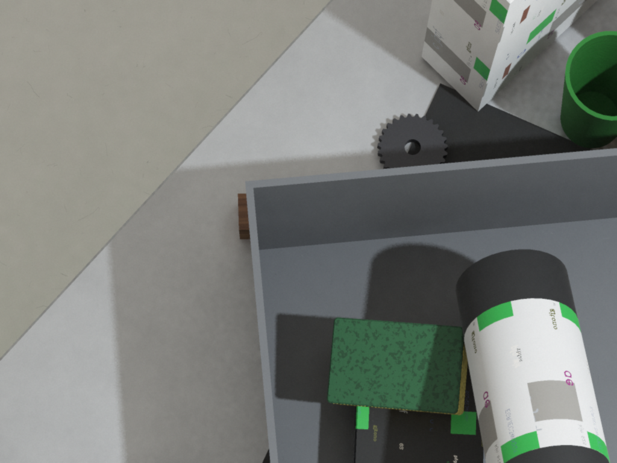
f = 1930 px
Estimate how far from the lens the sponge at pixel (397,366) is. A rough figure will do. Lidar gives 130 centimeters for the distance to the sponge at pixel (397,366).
130 centimeters
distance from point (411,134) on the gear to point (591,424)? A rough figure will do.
31 centimeters
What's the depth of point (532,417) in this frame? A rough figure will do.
119 centimeters
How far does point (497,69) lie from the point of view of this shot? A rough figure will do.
136 centimeters
